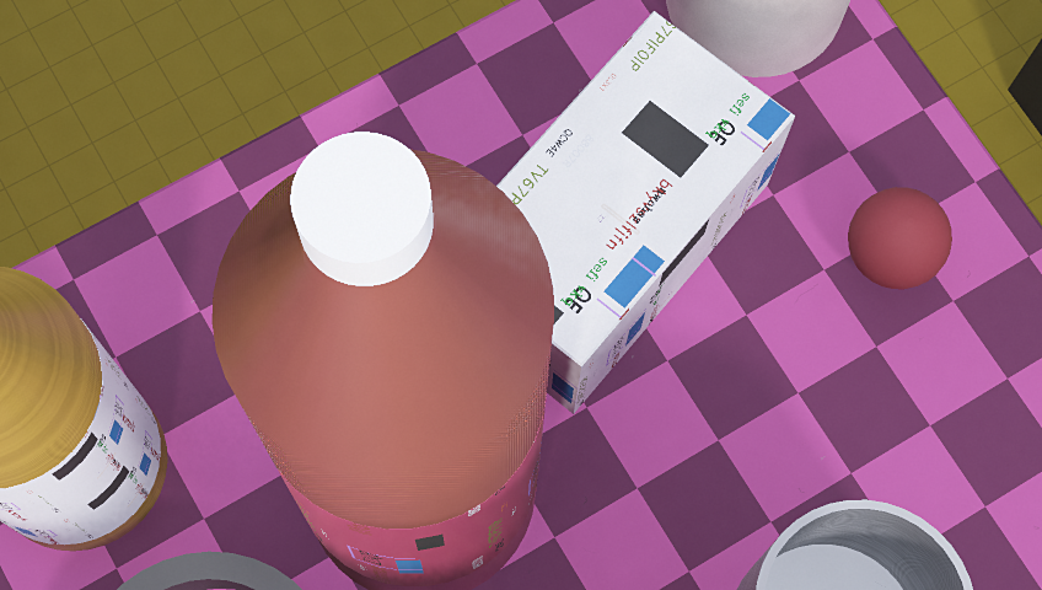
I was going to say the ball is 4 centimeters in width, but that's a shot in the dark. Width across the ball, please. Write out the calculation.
Depth ≈ 67.3 cm
Opposite edges: (848, 237), (951, 237)
Span in pixels = 951 − 848 = 103 px
Focal length ≈ 1750 px
Real span = depth × span in pixels / focal length = 67.3 × 103 / 1750 = 4.0 cm
